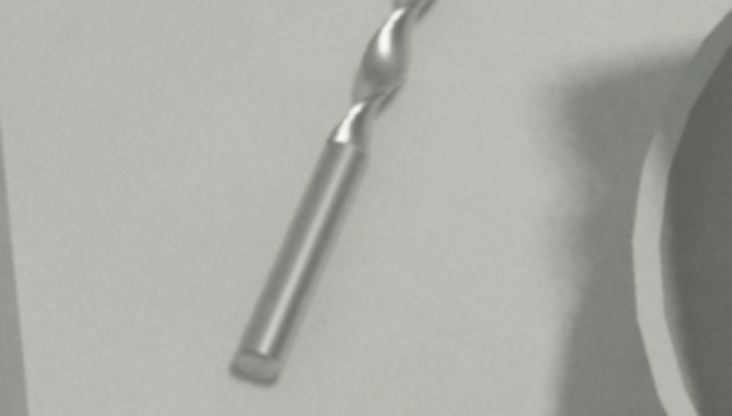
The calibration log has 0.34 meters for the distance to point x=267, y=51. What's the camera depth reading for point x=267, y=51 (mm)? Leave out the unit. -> 340
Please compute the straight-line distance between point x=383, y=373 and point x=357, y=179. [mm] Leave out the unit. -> 21
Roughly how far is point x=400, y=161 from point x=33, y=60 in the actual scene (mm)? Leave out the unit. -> 41
